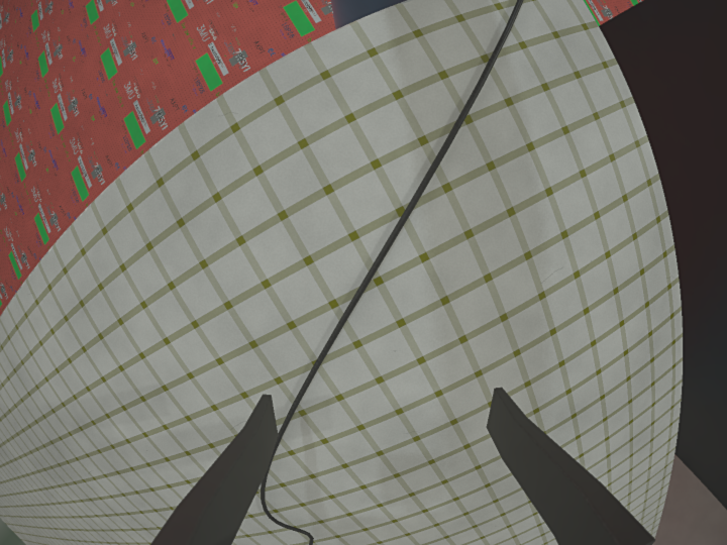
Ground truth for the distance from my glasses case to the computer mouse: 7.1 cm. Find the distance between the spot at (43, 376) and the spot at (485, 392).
About 32.7 cm
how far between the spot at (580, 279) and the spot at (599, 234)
About 2.7 cm
